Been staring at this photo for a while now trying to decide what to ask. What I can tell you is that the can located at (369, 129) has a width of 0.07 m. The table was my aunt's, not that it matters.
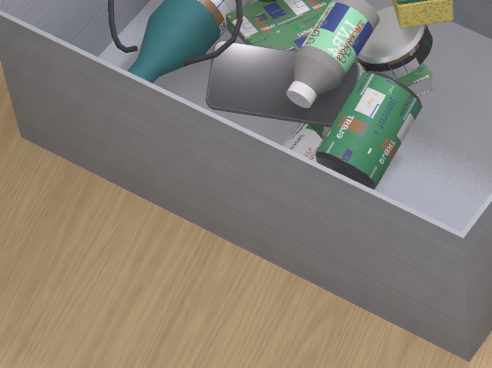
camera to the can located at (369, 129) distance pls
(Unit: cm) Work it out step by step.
Real size = 7.0 cm, as given
Edge pixels: (340, 112), (399, 145)
Size in the image = sqrt((399 - 340)**2 + (145 - 112)**2) = 68 px
Focal length ~ 2470 px
Depth = focal length * real size / size in the image = 2470 * 7.0 / 68 = 254.3 cm
